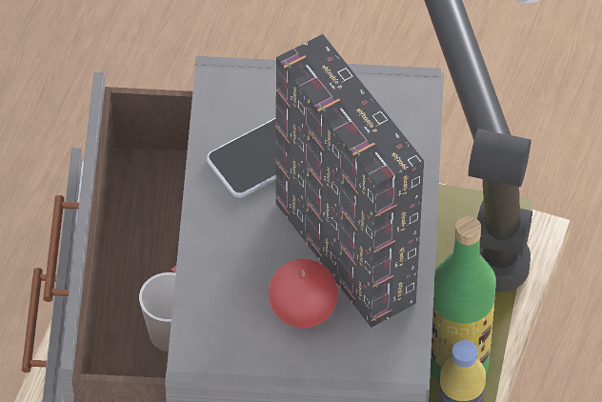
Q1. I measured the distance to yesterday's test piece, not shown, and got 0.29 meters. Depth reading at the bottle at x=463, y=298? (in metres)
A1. 4.52 meters.

